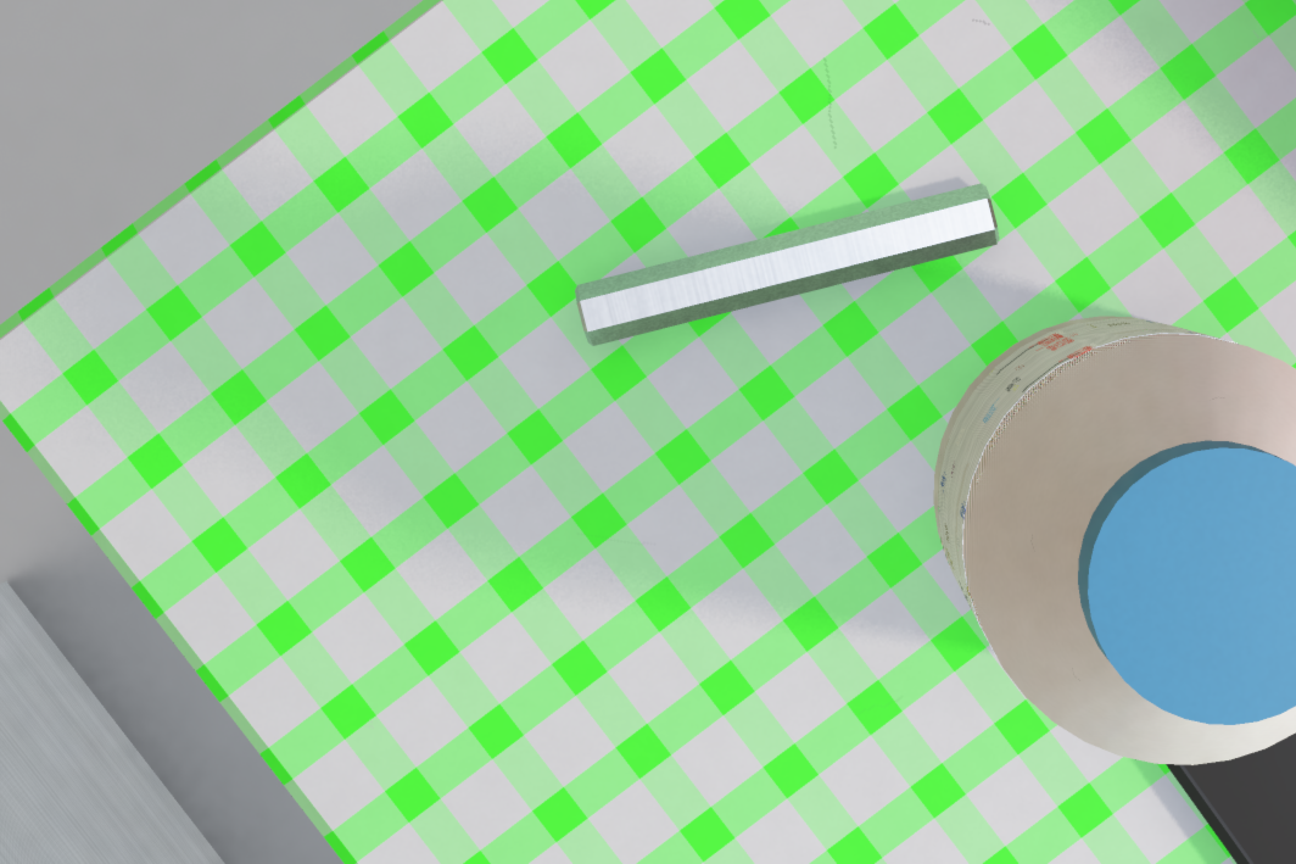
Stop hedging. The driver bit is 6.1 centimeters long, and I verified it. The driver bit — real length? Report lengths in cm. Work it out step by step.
Physical size ~ 6.1 cm (from the question)
So the length is 6.1 cm.
